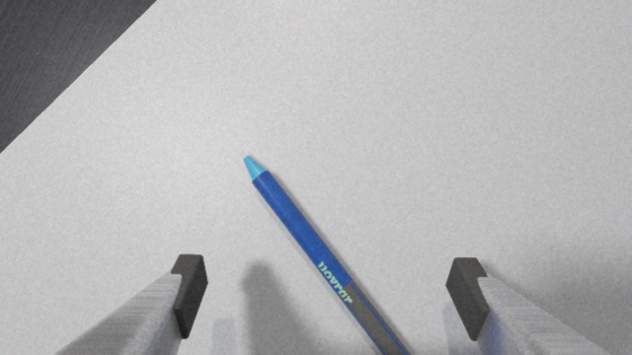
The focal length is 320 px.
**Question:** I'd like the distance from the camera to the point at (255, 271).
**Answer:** The depth is 150mm.

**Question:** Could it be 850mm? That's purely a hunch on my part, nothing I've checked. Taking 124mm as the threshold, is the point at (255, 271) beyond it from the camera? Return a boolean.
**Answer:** true

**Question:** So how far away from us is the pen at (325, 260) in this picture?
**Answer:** Roughly 138mm.

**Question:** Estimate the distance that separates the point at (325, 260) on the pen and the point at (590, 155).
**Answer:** Roughly 126mm in a straight line.

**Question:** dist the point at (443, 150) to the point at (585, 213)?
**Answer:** Looks like 66mm.

